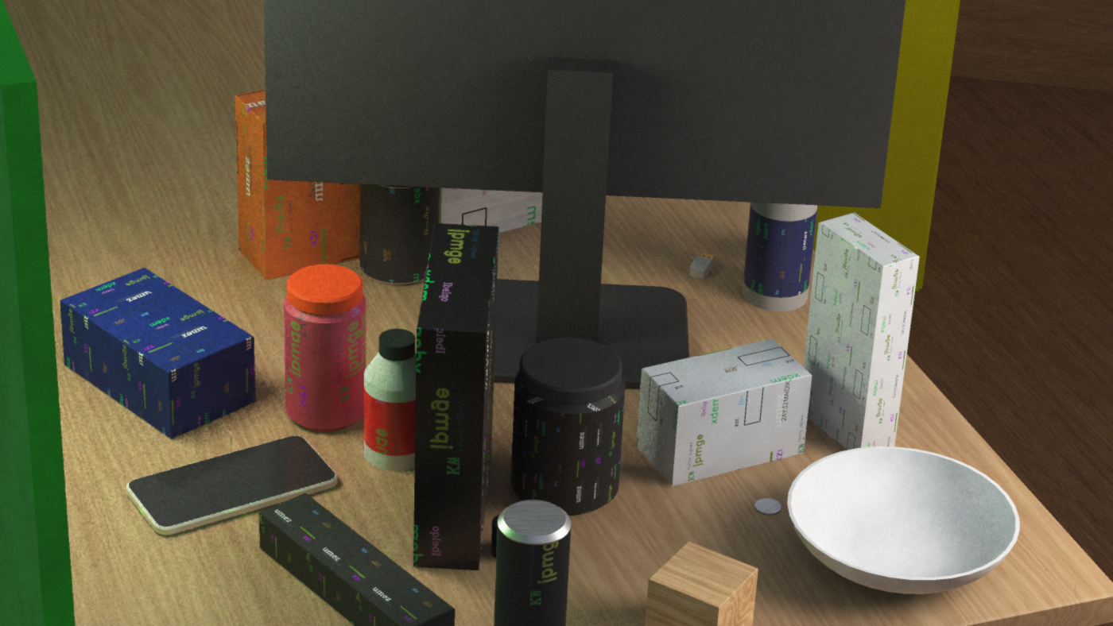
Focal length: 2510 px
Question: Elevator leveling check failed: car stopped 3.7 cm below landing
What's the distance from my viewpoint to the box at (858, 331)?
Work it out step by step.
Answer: Physical size ≈ 19.6 cm
Endpoints: (846, 448), (870, 224)
Size in pixels = sqrt((870 - 846)^2 + (448 - 224)^2) = 225 px
Depth = focal length * physical size / size in pixels = 2510 * 19.6 / 225 = 218.6 cm
